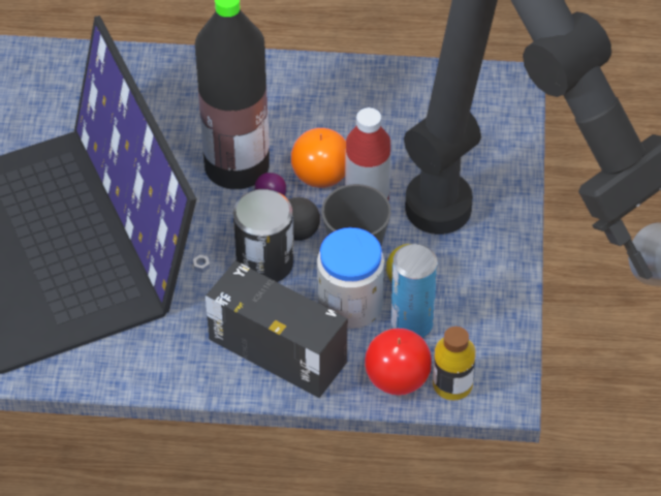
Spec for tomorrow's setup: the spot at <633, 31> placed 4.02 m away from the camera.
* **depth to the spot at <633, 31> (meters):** 4.16
